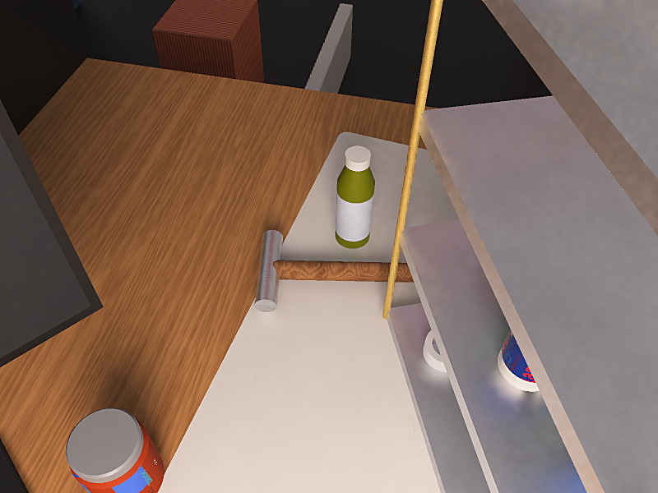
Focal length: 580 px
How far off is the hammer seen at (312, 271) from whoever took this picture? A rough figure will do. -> 72 centimeters
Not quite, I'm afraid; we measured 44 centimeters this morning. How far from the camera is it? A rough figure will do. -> 44 centimeters
